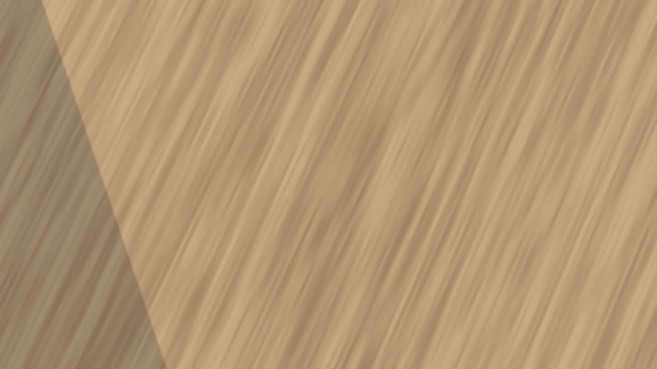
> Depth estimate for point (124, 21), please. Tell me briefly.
Estimated at 439 millimeters.
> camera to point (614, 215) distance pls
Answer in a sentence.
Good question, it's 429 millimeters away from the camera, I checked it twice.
It's 429 millimeters.
